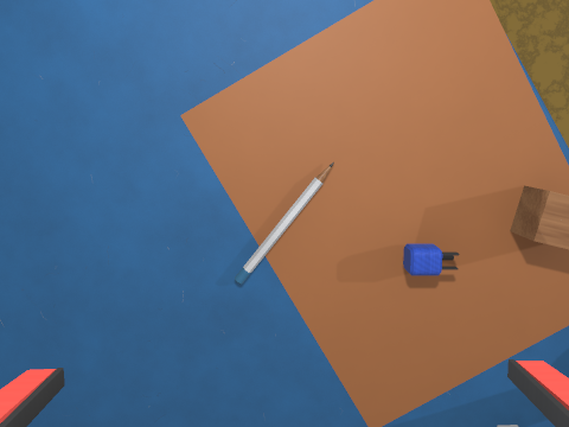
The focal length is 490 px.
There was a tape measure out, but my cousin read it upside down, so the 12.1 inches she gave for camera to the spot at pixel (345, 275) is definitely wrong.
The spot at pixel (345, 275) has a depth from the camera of 17 inches.
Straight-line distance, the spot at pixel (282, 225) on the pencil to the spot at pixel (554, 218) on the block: 8.6 inches.
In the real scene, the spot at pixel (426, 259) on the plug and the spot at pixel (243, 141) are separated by 7.1 inches, point to point.
